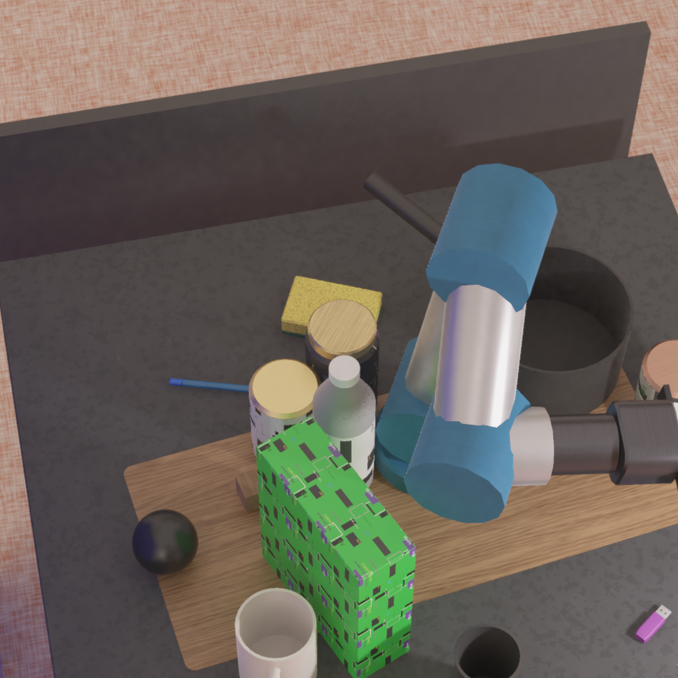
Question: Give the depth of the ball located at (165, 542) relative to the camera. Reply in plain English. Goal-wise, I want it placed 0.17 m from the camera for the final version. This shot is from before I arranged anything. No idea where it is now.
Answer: The camera is 1.92 m from the ball located at (165, 542).

